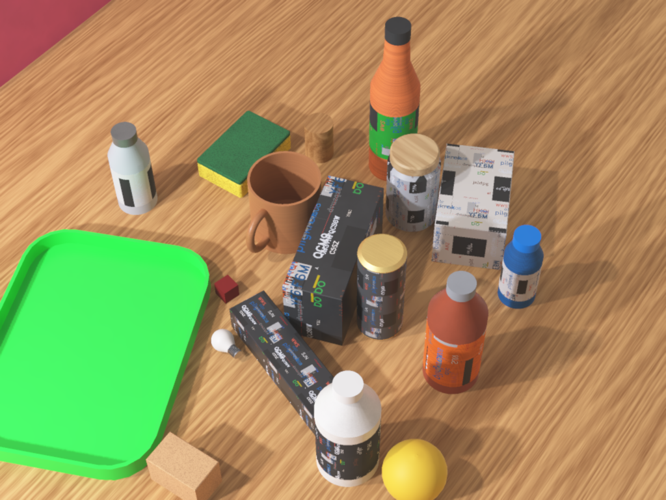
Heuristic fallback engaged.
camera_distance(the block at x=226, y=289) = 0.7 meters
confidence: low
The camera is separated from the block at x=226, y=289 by 1.4 meters.
